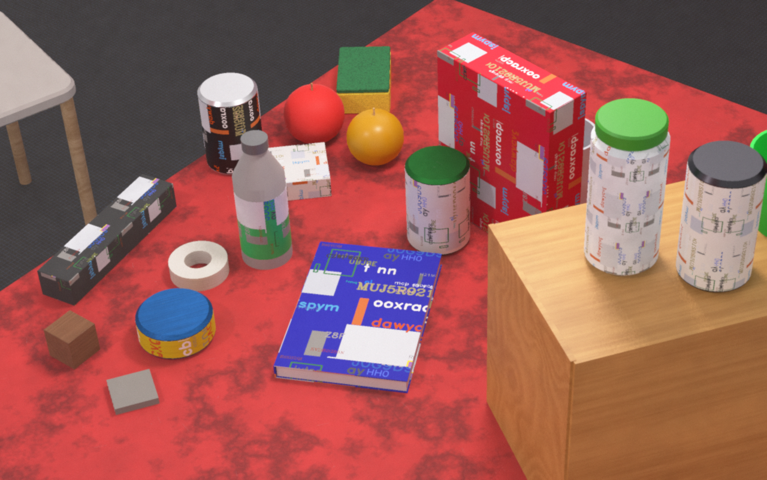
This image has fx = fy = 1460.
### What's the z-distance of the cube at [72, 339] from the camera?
Close to 1.56 metres.

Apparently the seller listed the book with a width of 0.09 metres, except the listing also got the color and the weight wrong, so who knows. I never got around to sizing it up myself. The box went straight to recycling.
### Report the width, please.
I'd say 0.15 metres.

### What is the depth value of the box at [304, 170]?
It's 1.8 metres away.

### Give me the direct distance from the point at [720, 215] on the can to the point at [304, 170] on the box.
Looks like 0.69 metres.

